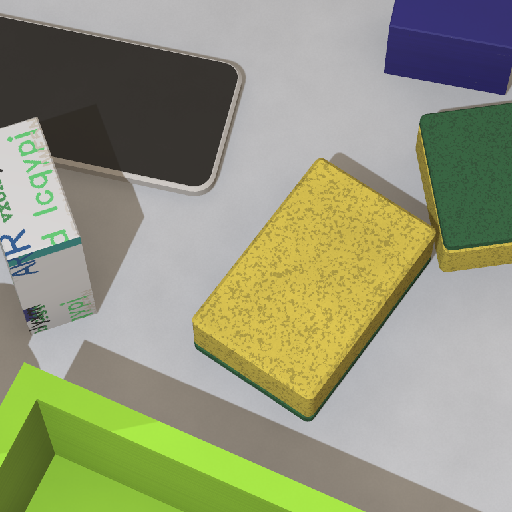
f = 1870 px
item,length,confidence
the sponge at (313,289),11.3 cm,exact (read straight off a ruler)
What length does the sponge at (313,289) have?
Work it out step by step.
Real size ≈ 11.3 cm (your figure)
So the length is 11.3 cm.
